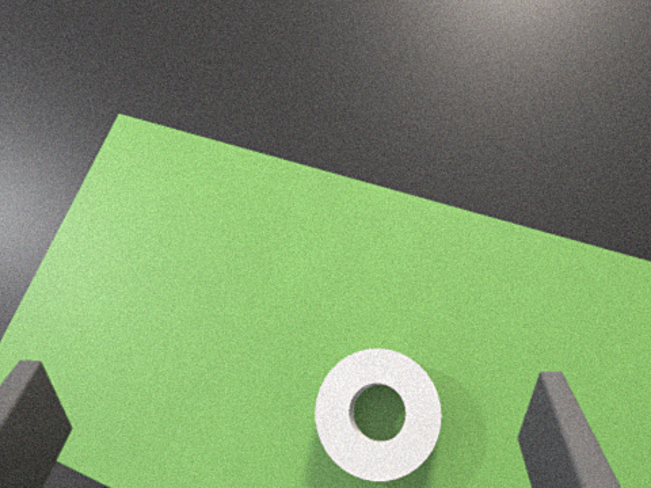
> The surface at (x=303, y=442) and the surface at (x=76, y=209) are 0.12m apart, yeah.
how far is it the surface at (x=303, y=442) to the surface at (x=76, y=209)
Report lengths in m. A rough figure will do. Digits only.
0.12
